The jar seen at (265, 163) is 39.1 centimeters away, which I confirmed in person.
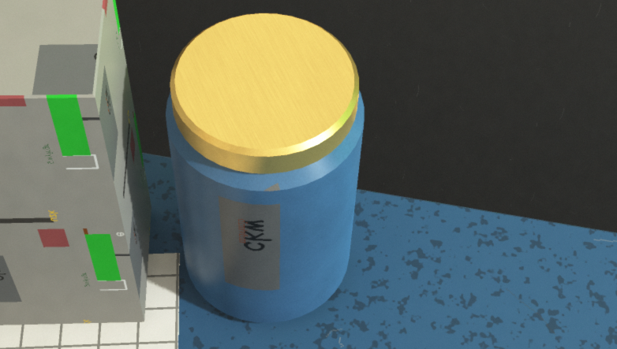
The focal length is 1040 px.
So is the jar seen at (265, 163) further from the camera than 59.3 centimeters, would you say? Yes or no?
No.
